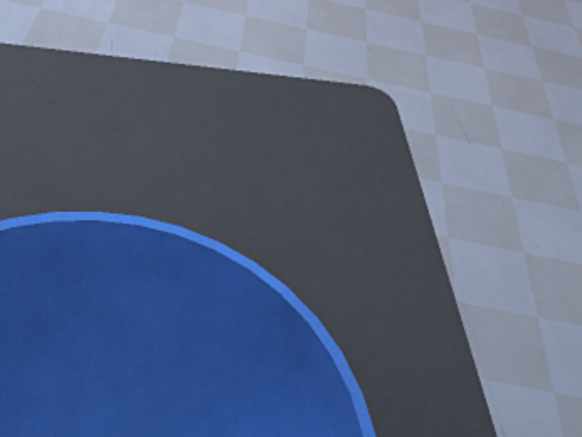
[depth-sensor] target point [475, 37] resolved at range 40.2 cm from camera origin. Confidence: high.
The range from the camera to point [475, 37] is 40.2 cm.
